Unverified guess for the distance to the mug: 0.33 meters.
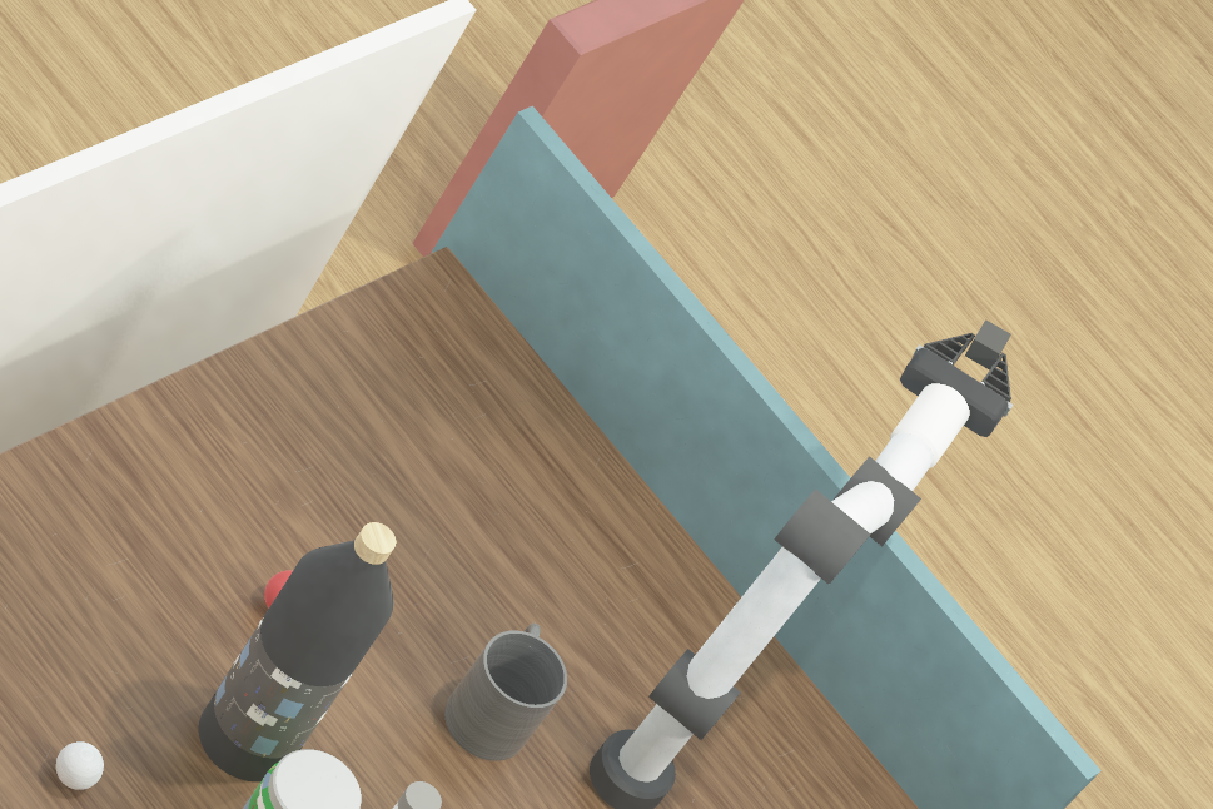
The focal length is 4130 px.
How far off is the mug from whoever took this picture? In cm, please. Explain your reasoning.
True size ≈ 11.8 cm
Edge pixels: (464, 749), (545, 642)
Apparent size = √((545 - 464)² + (749 - 642)²) = 134 px
Depth = focal length × true size / apparent size = 4130 × 11.8 / 134 = 363.7 cm
